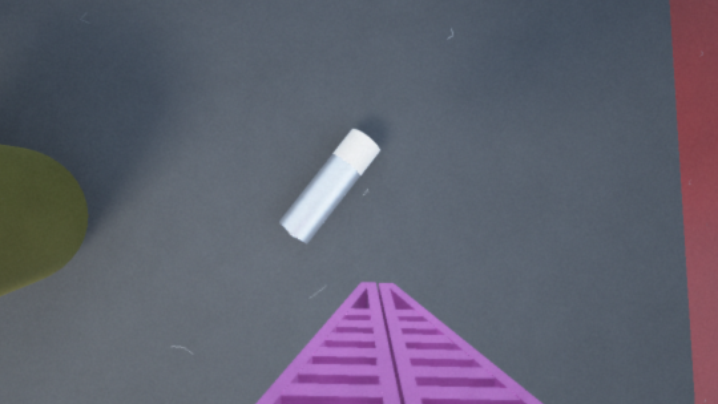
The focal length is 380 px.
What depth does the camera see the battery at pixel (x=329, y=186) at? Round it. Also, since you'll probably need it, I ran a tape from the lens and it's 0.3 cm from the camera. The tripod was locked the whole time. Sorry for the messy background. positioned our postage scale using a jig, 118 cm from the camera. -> Roughly 21 cm. The 0.3 cm figure must have the wrong number or unit.
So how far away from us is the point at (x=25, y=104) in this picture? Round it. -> 20 cm
